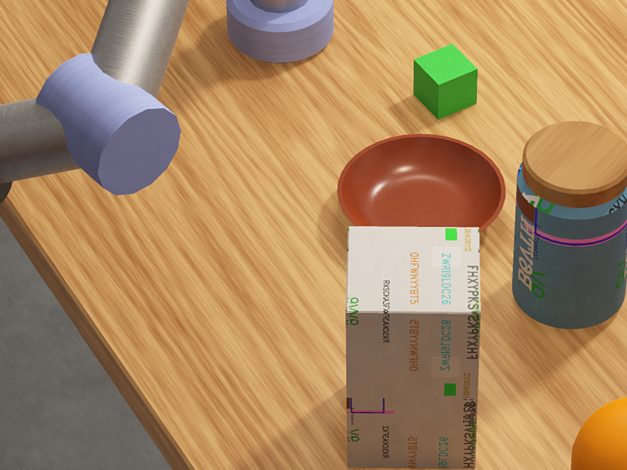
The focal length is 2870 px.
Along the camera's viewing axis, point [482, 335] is 5.8 feet out.
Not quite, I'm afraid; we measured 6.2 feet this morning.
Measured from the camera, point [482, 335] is 6.2 feet away.
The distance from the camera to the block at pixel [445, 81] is 6.6 feet.
